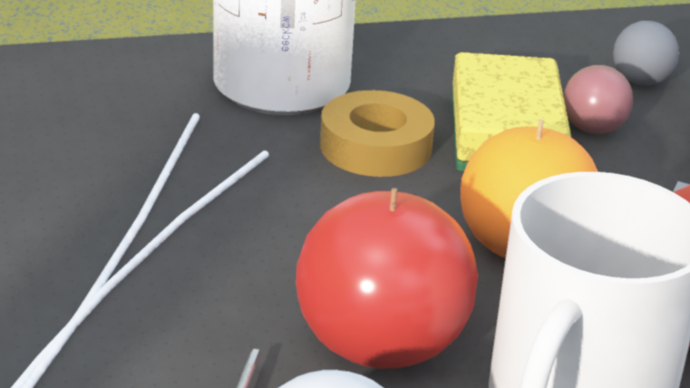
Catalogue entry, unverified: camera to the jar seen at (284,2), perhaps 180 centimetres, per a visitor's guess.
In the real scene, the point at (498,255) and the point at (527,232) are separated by 11.1 centimetres, point to point.
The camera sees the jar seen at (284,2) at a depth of 78.6 centimetres.
